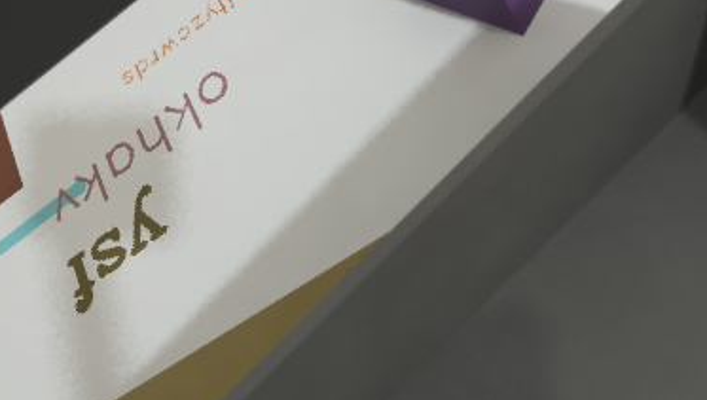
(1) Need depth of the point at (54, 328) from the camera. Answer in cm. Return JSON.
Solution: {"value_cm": 22.6}
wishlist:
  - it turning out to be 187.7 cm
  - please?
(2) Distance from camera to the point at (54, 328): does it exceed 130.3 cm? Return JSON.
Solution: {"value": false}
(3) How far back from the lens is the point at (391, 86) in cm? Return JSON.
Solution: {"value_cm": 20.1}
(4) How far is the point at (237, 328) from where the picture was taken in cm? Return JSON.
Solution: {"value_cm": 19.7}
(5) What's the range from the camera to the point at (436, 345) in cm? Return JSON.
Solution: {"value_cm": 16.7}
